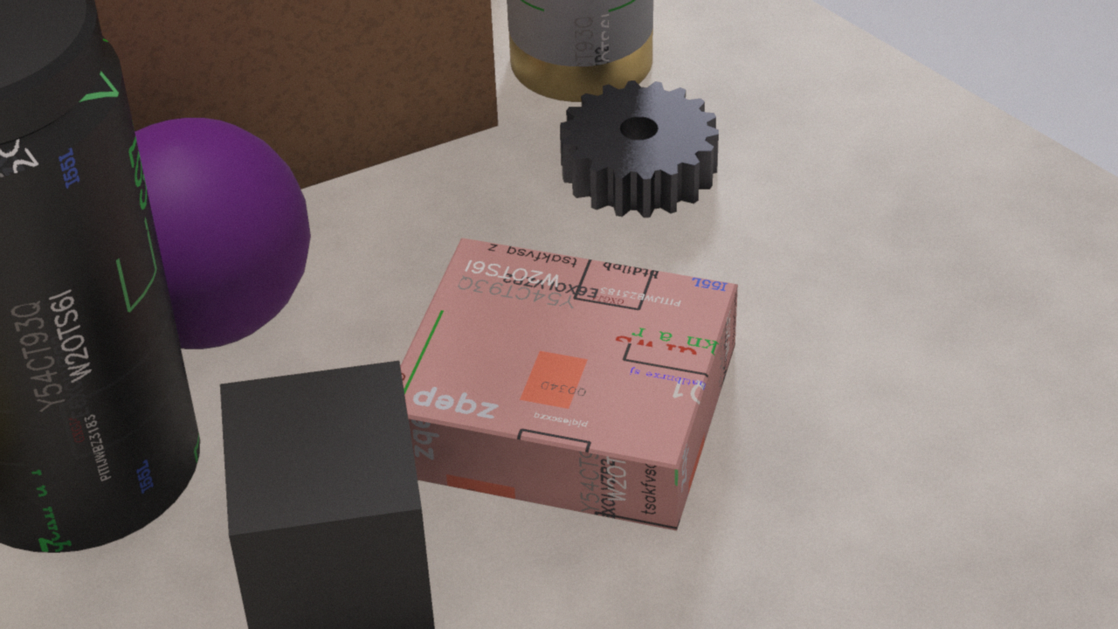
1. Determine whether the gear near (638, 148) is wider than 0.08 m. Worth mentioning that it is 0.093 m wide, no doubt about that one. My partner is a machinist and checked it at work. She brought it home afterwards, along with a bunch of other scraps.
Yep.
